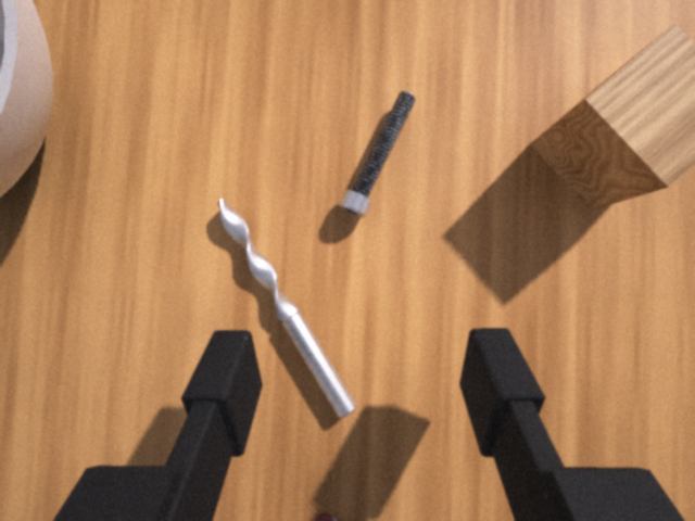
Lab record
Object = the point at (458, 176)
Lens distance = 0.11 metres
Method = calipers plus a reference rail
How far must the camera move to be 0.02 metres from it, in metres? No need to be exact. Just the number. 0.09
